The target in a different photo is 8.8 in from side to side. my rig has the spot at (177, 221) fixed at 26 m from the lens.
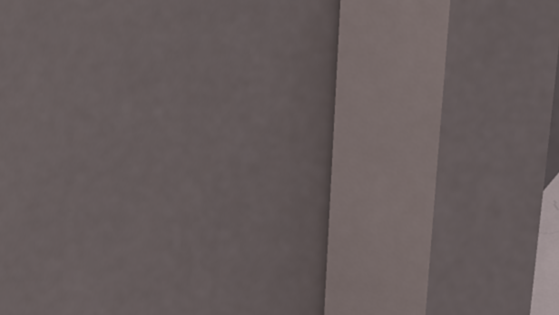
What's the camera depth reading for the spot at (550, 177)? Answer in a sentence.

It's roughly 33.3 in from the lens.

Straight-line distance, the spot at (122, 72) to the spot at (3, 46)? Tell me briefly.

Roughly 1.9 in in a straight line.

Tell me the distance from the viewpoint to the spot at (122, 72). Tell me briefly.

About 23.9 in from the camera.

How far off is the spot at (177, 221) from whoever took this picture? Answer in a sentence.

I think there's been a mix-up: it looks like 25.7 in, not 26 m.

